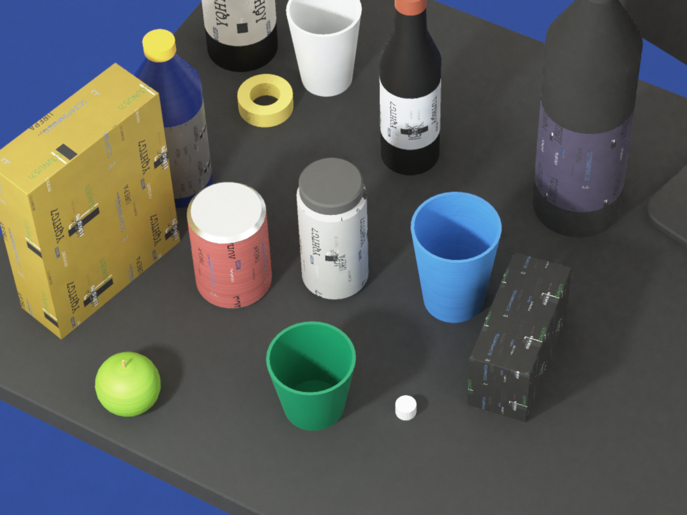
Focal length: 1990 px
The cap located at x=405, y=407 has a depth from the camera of 1.83 meters.
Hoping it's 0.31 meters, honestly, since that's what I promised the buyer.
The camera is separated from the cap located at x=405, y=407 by 1.83 meters.
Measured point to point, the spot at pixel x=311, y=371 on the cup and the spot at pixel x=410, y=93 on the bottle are 0.29 meters apart.
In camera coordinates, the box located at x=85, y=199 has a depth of 1.8 meters.
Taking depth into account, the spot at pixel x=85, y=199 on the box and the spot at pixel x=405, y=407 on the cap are 0.35 meters apart.
